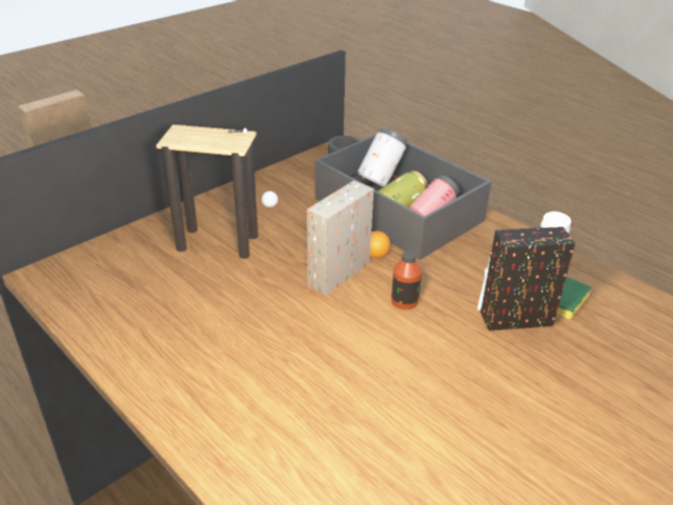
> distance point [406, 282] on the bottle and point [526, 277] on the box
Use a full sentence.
The vector from point [406, 282] on the bottle to point [526, 277] on the box has a length of 0.8 feet.
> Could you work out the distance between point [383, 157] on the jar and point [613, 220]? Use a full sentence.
A string stretched from point [383, 157] on the jar to point [613, 220] would measure 7.1 feet.
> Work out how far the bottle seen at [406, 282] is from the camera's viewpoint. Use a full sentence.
Along the camera's viewing axis, the bottle seen at [406, 282] is 4.8 feet out.
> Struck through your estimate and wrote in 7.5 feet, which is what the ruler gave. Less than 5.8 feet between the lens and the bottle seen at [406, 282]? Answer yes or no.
No.
